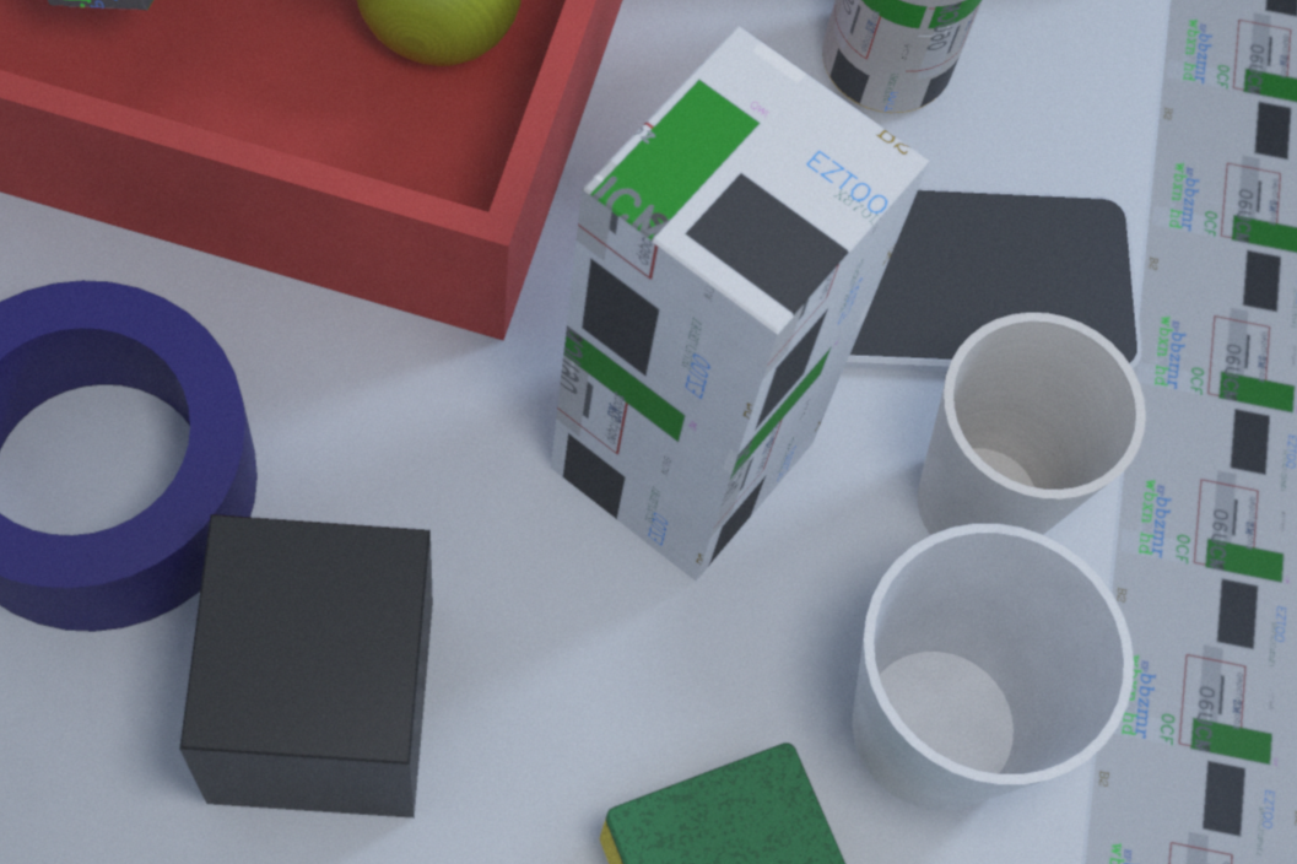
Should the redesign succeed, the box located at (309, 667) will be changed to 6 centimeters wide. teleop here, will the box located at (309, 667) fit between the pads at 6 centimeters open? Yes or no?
no
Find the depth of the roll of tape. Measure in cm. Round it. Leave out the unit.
73
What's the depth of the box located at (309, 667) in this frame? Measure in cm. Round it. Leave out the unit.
64
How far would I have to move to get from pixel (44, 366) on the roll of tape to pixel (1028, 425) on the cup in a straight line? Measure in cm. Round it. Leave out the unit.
35
